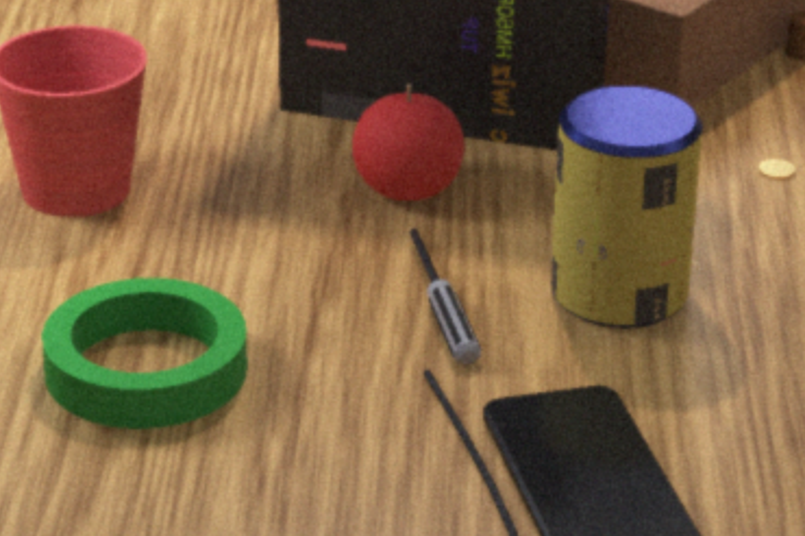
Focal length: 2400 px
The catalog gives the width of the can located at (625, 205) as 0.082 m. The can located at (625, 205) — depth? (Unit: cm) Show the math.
Physical size = 8.2 cm (your figure)
Endpoints: (555, 201), (696, 213)
Size in pixels = sqrt((696 - 555)^2 + (213 - 201)^2) = 142 px
Depth = focal length * physical size / size in pixels = 2400 * 8.2 / 142 = 138.6 cm
